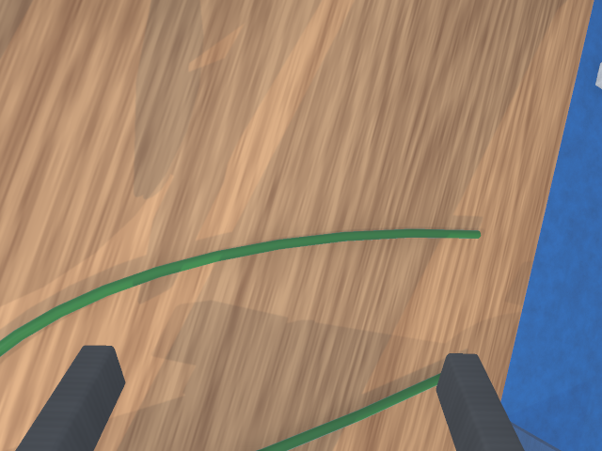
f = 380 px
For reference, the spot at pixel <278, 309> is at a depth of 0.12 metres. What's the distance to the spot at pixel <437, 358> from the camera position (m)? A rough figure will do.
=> ~0.14 metres
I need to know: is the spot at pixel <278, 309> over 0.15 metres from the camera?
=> No
